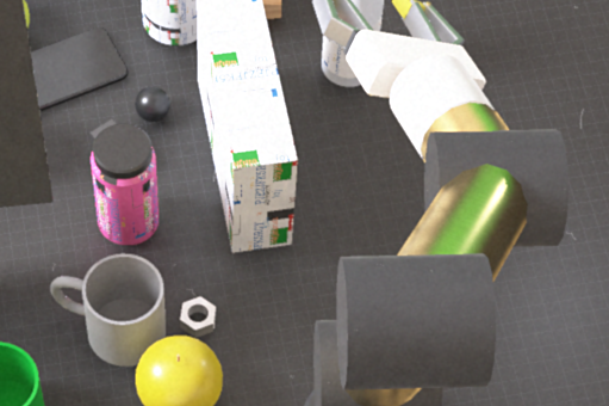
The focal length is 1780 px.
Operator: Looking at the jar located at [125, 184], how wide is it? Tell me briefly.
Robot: 6 cm wide.
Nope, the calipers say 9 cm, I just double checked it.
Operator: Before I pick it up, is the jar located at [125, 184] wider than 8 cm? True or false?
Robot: true
